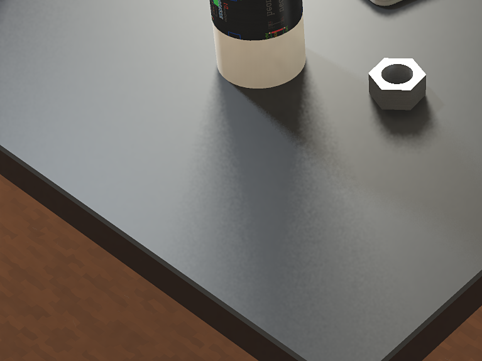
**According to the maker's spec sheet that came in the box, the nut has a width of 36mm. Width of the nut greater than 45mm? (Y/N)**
N

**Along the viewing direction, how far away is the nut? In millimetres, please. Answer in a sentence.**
The depth of the nut is 923mm.

